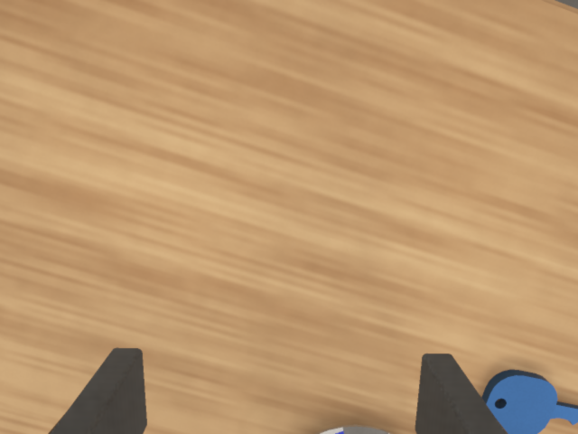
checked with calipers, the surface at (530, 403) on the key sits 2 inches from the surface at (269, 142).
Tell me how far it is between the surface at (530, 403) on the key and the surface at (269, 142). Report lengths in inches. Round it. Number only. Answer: 2
